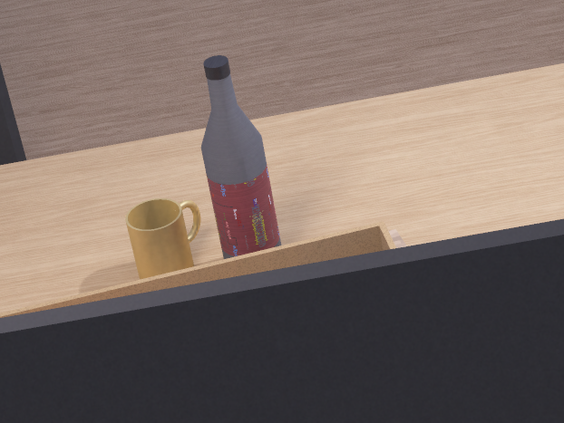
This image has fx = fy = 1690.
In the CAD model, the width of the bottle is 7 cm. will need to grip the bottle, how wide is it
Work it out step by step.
Physical size: about 7.0 cm (from the question)
There's nothing to calculate: the width is 7.0 cm.
